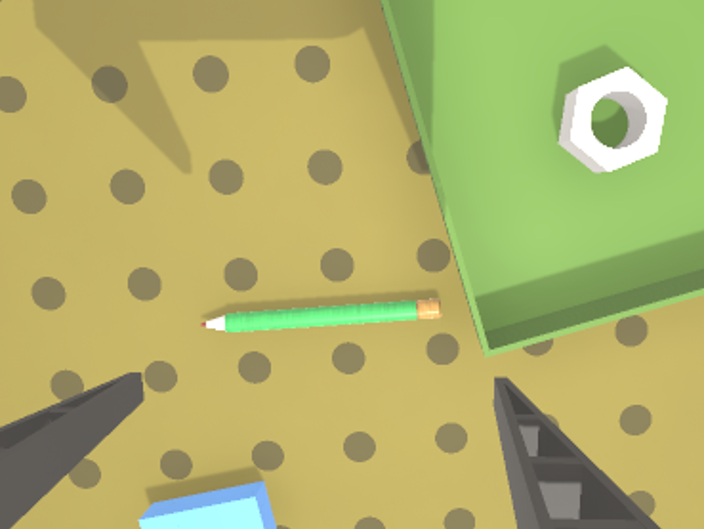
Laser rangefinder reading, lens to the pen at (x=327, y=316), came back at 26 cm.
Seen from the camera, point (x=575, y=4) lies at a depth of 22.9 cm.
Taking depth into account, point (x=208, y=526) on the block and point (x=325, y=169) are 18.6 cm apart.
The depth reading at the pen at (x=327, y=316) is 26 cm.
